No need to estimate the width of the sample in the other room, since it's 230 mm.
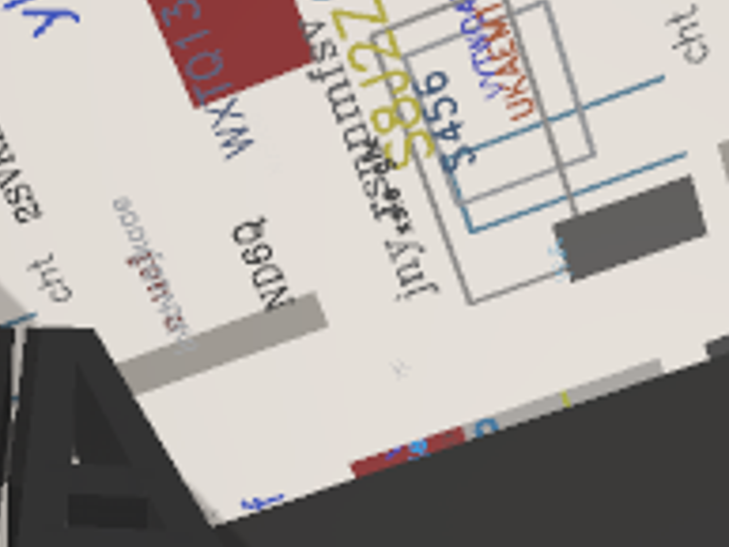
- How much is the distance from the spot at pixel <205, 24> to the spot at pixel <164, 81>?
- 9 mm.
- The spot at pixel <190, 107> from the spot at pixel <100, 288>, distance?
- 28 mm.
